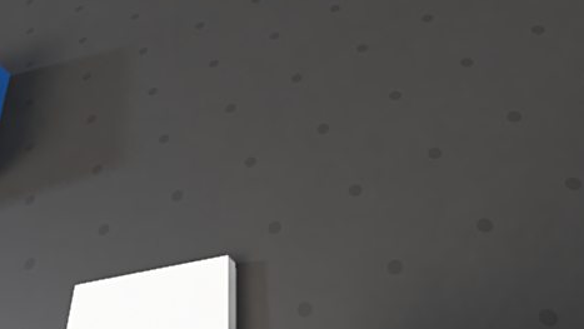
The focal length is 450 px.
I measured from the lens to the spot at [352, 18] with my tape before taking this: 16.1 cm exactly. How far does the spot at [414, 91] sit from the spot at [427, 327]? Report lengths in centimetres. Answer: 7 cm
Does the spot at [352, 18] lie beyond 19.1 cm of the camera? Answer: no
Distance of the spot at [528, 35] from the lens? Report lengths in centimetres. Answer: 13.6 cm
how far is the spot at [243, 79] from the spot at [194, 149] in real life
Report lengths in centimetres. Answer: 3.1 cm
